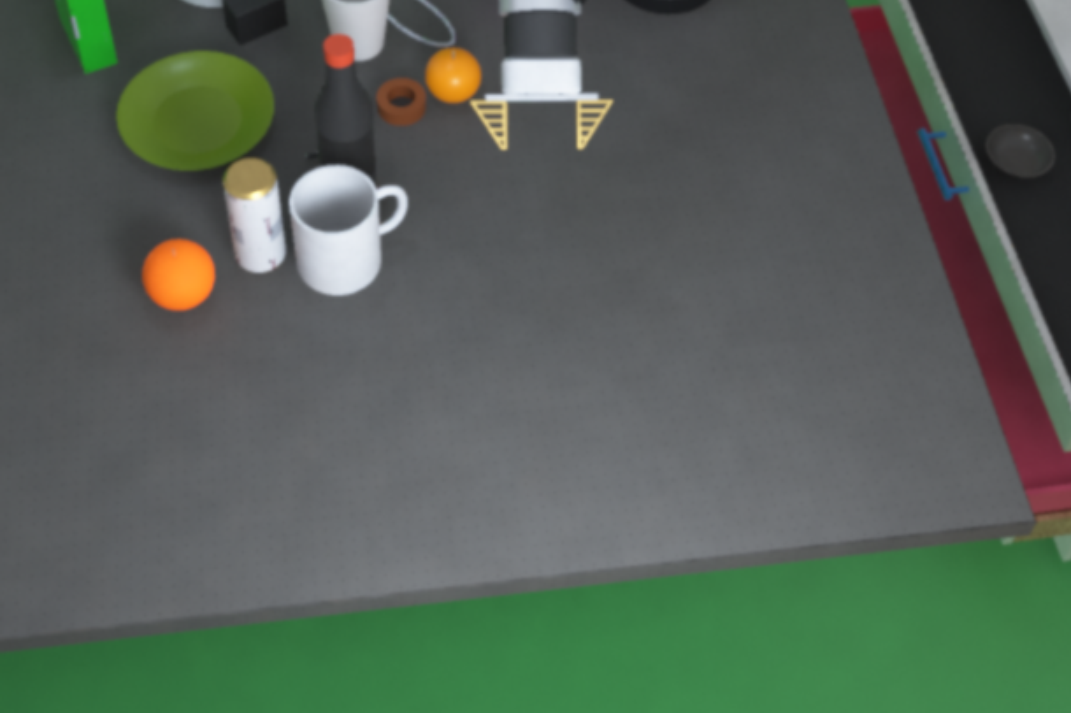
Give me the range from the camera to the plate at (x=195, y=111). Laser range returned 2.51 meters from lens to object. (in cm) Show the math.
Depth ≈ 251.0 cm (your figure)
So the depth is 251.0 cm.
